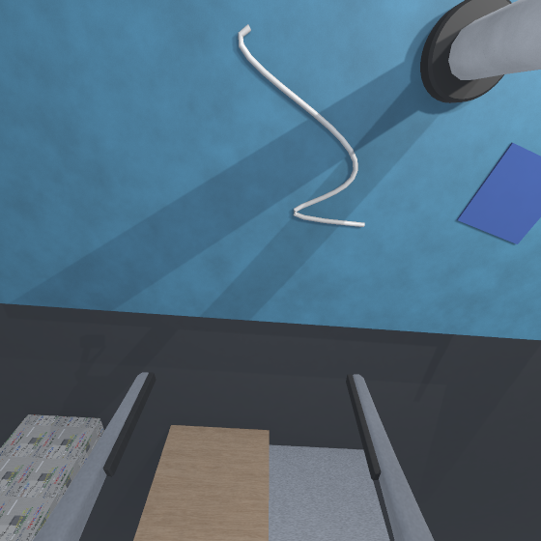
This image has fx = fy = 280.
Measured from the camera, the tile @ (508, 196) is 14.7in away.
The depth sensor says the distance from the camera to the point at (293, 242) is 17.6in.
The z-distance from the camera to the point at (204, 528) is 52in.
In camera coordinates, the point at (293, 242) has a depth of 17.6in.
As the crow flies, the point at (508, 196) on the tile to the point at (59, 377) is 79.4in.
